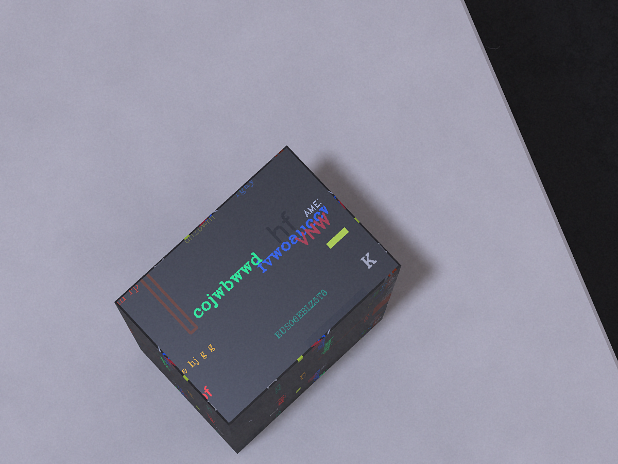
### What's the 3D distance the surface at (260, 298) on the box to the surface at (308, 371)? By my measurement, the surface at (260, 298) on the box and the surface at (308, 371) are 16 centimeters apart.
16 centimeters

